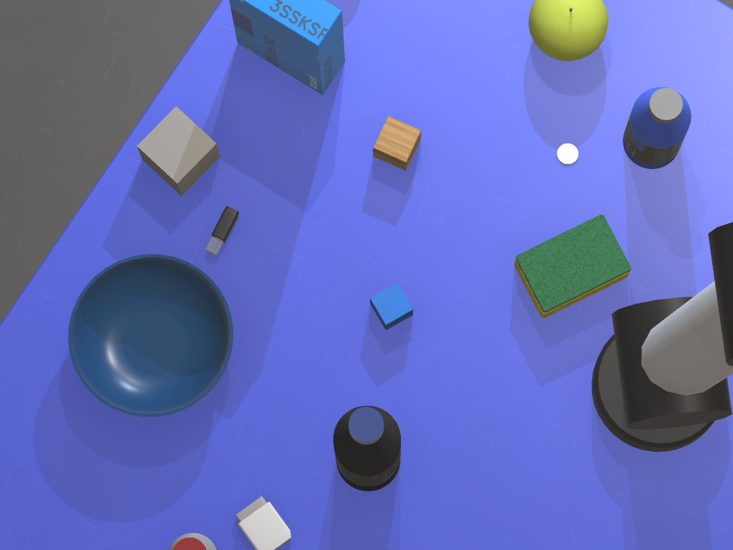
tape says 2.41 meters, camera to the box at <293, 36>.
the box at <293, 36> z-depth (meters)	2.41
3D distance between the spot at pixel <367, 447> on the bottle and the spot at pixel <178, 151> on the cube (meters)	0.37
